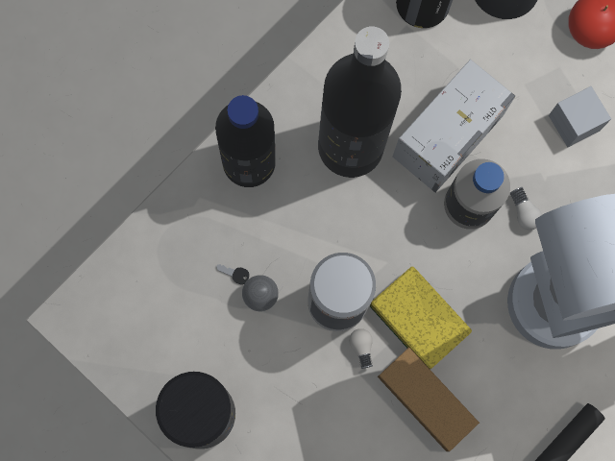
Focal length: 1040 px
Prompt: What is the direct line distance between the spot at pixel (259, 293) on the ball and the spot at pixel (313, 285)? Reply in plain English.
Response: Just about 9.9 cm.

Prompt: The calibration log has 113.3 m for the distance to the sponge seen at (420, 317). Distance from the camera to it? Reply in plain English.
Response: I think there's been a mix-up: it looks like 113.3 cm, not 113.3 m.

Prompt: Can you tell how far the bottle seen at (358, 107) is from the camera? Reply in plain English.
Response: The camera is 99 cm from the bottle seen at (358, 107).

